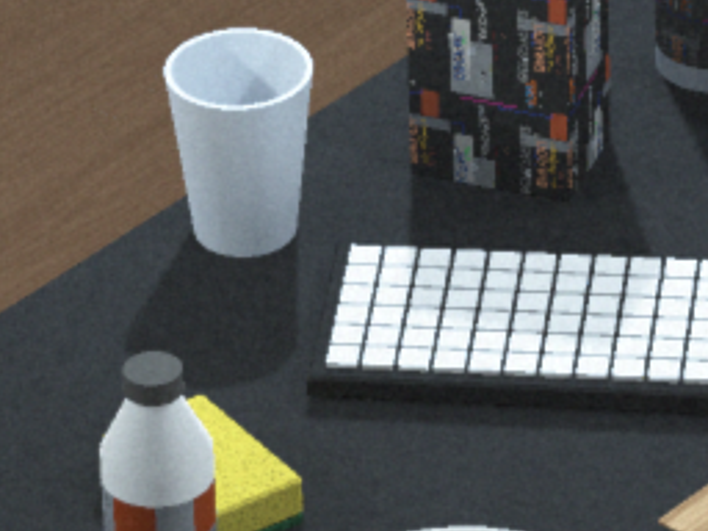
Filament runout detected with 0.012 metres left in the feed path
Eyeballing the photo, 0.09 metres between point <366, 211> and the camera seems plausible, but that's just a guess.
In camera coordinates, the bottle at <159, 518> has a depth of 4.38 metres.
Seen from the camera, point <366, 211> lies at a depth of 4.77 metres.
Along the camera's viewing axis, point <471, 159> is 4.77 metres out.
